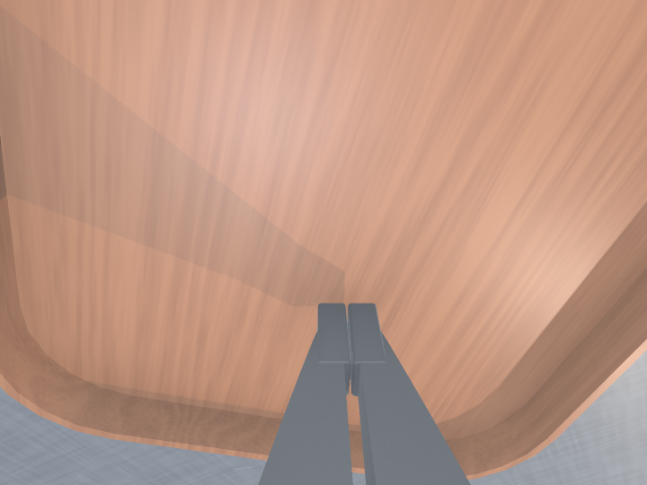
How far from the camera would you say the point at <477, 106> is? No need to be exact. Looks like 4 in.
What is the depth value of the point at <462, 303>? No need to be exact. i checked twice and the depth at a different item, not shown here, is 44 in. I'd estimate 6 in.
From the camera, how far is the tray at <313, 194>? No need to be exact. I'd estimate 5 in.
